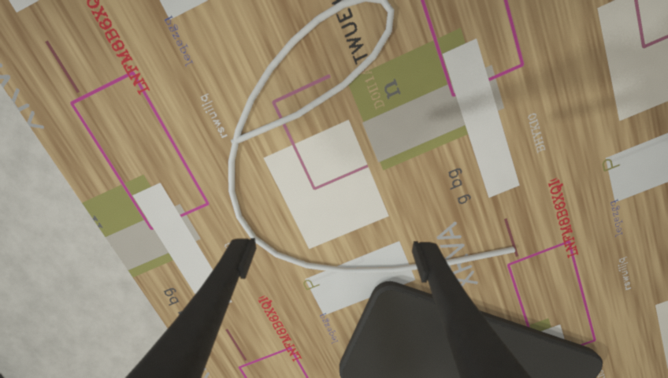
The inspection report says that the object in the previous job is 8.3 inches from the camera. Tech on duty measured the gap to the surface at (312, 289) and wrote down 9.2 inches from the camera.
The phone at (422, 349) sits 9.3 inches from the camera.
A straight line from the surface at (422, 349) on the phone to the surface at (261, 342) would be 5 inches long.
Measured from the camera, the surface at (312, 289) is 9.2 inches away.
